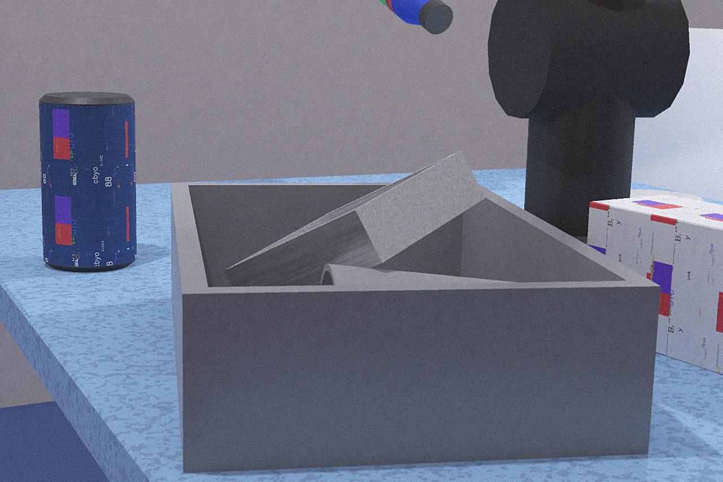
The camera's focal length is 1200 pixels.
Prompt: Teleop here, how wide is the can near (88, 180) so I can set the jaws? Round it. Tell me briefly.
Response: It's about 6 cm across.

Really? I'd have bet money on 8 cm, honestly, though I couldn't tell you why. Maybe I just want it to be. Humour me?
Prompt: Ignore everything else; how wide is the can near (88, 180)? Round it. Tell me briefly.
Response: I'd say 6 cm.

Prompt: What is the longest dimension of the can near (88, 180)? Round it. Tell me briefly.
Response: 12 cm end to end.

